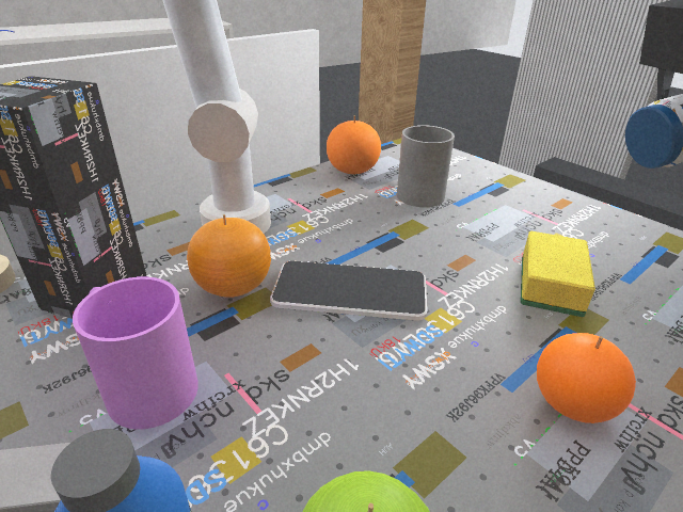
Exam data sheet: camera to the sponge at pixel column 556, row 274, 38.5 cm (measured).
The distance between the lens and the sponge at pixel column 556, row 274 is 38.5 cm.
